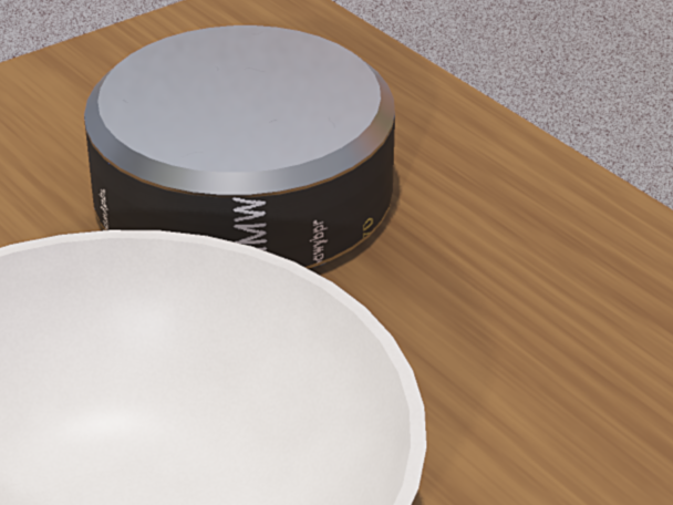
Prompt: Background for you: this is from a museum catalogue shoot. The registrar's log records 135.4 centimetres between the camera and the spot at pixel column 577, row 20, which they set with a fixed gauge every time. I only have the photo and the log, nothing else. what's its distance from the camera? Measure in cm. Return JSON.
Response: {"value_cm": 135.4}

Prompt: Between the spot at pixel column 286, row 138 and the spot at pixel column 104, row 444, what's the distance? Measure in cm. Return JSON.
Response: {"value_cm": 7.2}

